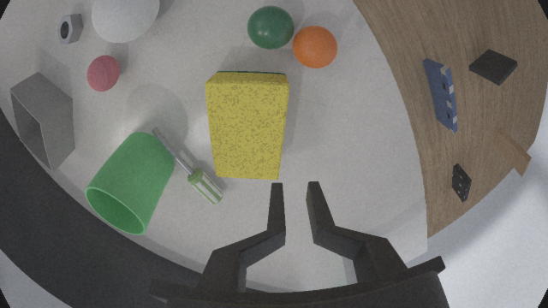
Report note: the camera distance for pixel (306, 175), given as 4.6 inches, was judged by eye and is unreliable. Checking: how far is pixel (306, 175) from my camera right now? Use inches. 10.5
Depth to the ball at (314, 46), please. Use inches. 5.1
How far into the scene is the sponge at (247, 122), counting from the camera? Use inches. 6.6
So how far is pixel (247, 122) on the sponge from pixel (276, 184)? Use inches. 3.8
